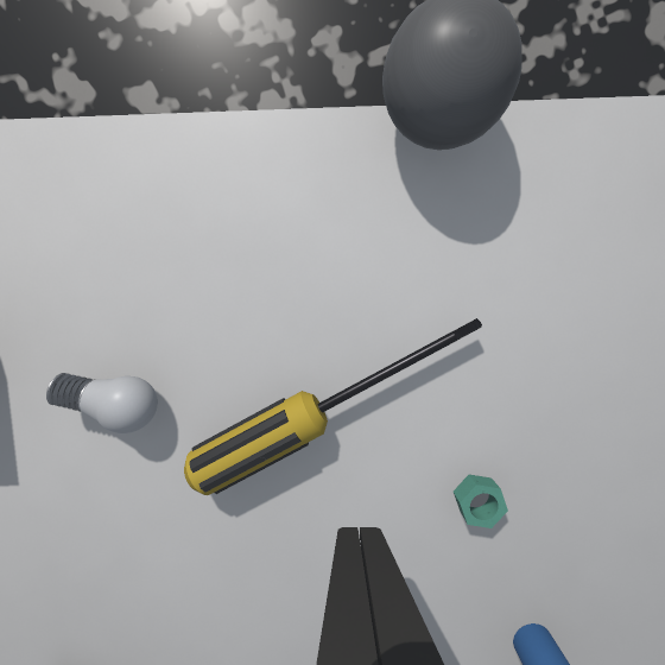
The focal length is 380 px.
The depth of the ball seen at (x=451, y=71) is 3.9 in.
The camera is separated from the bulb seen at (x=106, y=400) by 5 in.
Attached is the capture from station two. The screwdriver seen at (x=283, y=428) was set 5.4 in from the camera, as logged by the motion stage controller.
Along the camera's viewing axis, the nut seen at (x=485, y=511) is 6.2 in out.
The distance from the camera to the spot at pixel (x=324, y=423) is 5.6 in.
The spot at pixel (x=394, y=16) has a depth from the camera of 5.5 in.
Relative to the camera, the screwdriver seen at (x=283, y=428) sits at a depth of 5.4 in.
